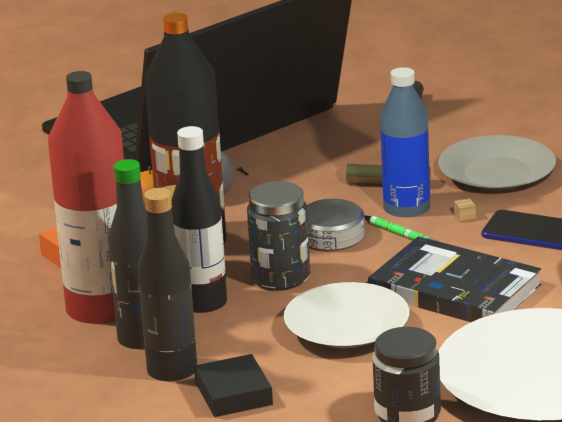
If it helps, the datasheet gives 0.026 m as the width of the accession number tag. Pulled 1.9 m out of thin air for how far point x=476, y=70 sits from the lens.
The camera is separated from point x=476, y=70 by 3.68 m.
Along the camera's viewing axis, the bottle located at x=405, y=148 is 3.24 m out.
